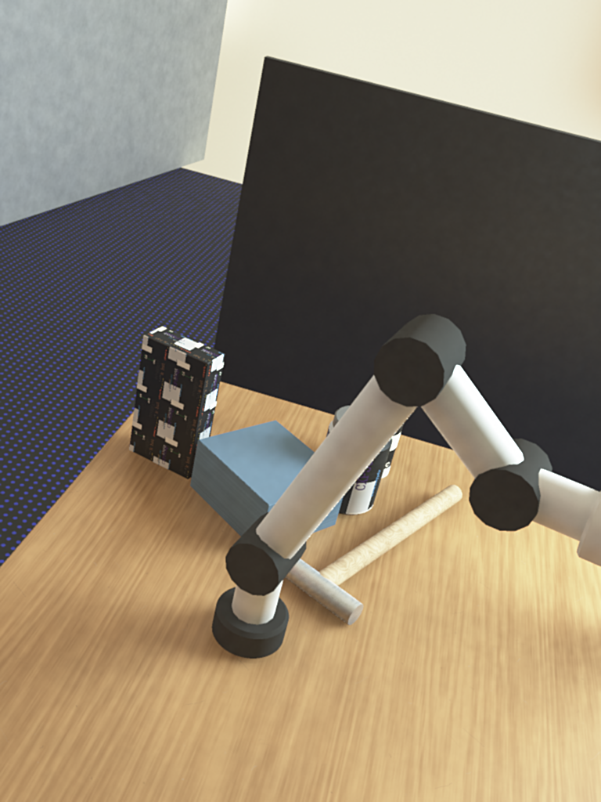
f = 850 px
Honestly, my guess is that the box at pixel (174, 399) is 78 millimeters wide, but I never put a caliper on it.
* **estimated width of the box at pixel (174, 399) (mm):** 102
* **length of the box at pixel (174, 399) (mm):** 176
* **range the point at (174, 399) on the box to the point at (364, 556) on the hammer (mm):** 301
